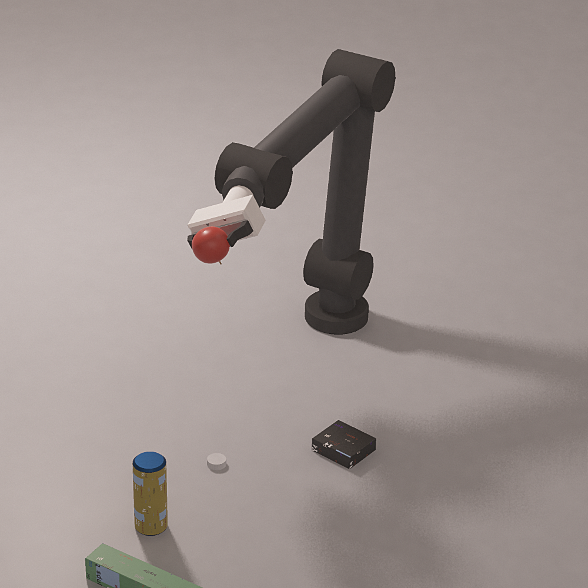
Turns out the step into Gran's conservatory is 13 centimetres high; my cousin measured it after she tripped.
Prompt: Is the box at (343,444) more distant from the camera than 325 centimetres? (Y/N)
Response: N

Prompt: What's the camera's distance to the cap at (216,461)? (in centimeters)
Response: I'd say 272 centimetres.

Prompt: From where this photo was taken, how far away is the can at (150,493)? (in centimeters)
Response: 252 centimetres from the camera.

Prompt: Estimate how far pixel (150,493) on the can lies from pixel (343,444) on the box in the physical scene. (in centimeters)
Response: Around 39 centimetres.

